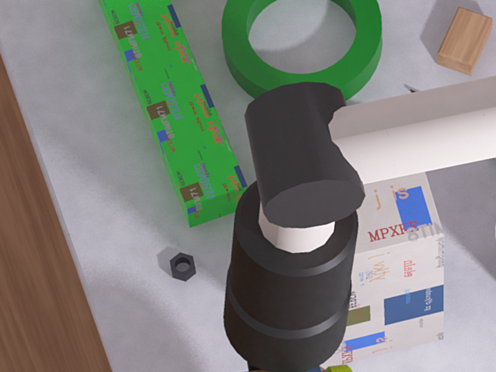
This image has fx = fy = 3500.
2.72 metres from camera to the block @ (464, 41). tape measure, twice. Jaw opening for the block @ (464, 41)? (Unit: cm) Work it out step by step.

Distance ≈ 272.0 cm (as stated)
Edge pixels: (446, 32), (482, 49)
Size in the image = √((482 - 446)² + (49 - 32)²) = 40 px
True size = distance × size in the image / focal length = 272.0 × 40 / 3500 = 3.1 cm
